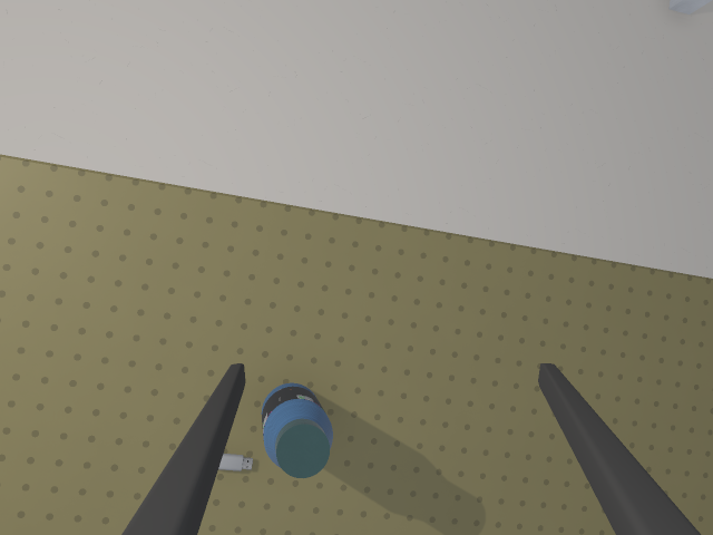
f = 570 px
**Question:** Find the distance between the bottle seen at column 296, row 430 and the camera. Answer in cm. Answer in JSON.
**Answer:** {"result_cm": 31.6}

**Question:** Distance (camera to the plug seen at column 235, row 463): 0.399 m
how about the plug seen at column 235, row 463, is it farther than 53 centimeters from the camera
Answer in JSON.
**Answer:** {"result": false}

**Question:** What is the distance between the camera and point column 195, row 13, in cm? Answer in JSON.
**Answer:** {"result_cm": 117.8}

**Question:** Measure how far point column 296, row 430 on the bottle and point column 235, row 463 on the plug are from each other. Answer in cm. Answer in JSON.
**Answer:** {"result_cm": 10.8}

